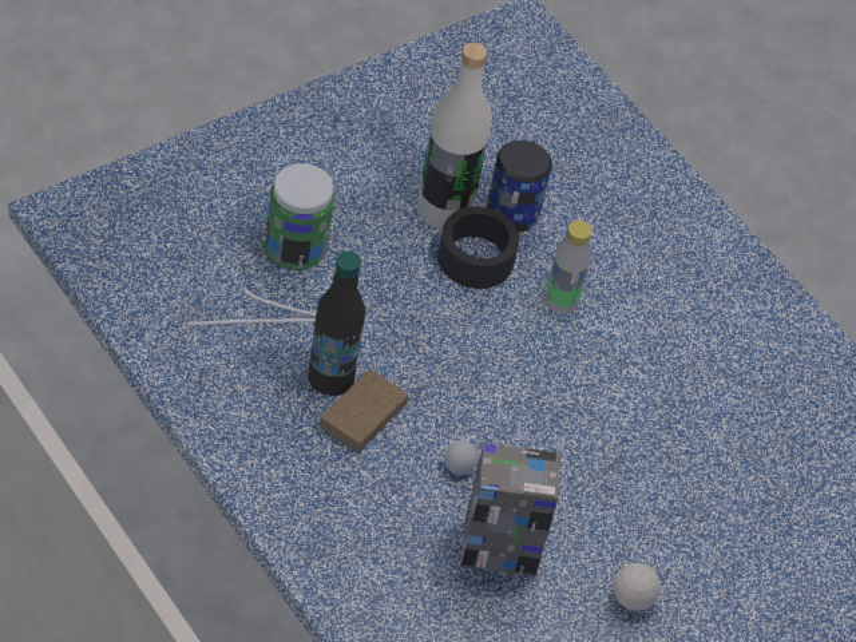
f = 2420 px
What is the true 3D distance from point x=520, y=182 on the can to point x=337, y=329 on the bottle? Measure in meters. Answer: ~0.38 metres
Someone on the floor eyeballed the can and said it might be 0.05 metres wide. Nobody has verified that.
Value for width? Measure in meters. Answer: ~0.07 metres
